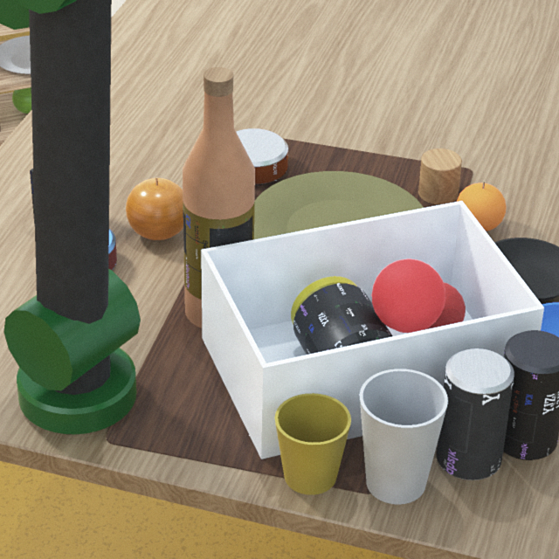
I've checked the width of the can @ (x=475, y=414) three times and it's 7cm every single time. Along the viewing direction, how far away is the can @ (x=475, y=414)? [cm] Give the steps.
True size ≈ 7.0 cm (as stated)
Edge pixels: (446, 410), (507, 419)
Size in the image = √((507 - 446)² + (419 - 410)²) = 62 px
Focal length ≈ 1600 px
Depth = focal length × true size / size in the image = 1600 × 7.0 / 62 = 180.6 cm
